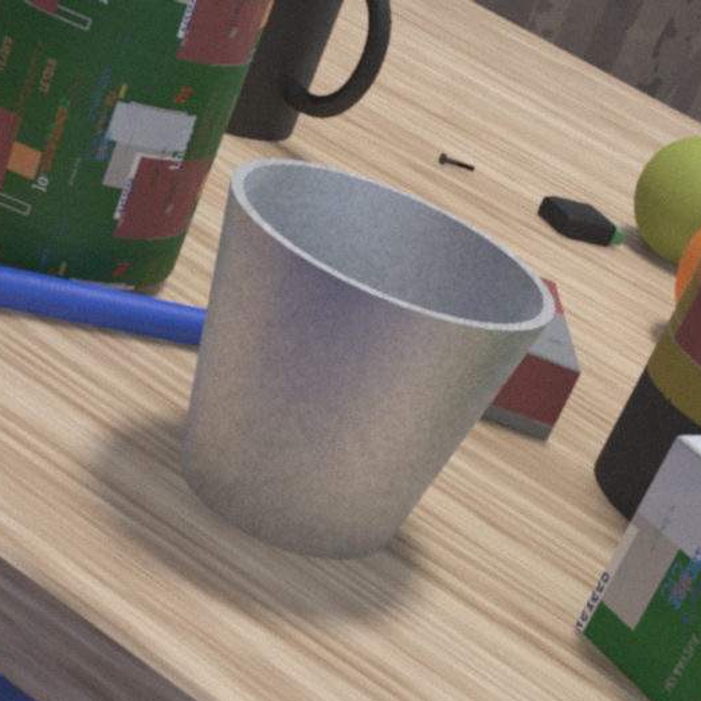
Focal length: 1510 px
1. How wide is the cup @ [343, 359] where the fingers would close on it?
71mm.
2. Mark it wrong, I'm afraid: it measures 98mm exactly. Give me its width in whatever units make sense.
98mm.
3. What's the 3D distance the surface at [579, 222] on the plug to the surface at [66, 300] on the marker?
485mm.
